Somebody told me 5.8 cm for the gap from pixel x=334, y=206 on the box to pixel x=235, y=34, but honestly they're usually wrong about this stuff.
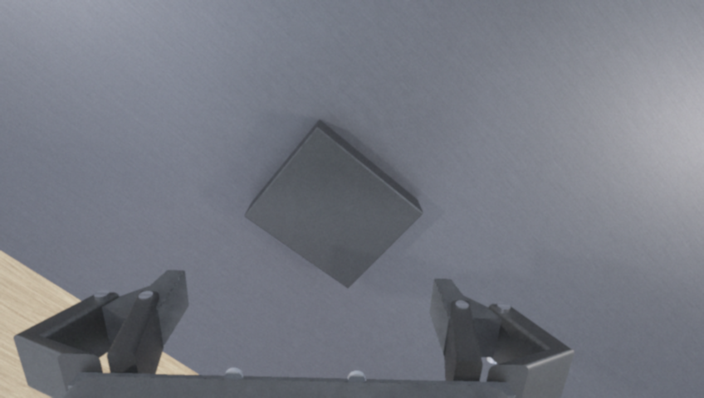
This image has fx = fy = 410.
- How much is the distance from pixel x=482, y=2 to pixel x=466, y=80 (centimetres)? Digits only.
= 4.1
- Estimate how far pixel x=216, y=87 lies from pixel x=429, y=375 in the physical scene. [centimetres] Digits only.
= 25.8
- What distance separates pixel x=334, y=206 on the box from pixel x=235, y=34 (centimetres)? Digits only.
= 10.8
